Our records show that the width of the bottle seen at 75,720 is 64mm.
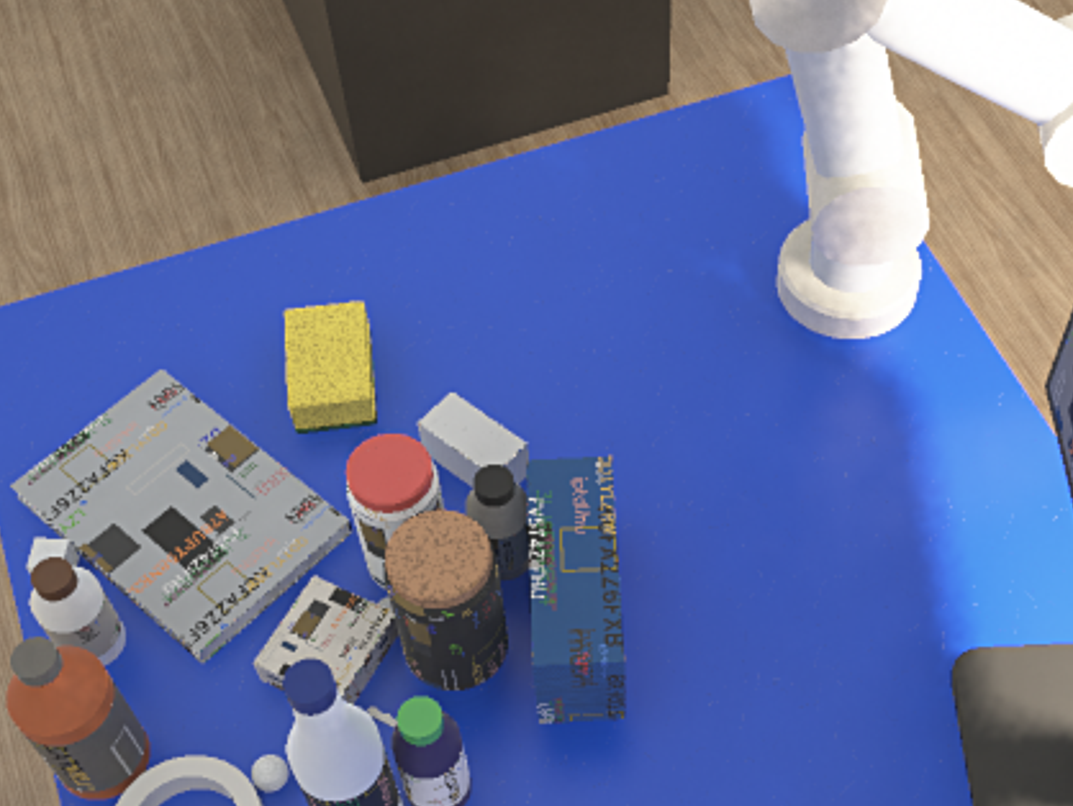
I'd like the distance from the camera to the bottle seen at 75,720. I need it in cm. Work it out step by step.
True span ~ 6.4 cm (given)
Edge pixels: (33, 747), (114, 684)
Apparent span = sqrt((114 - 33)**2 + (747 - 684)**2) = 103 px
Focal length ~ 1570 px
Distance from the camera = focal length * true span / apparent span = 1570 * 6.4 / 103 = 97.6 cm
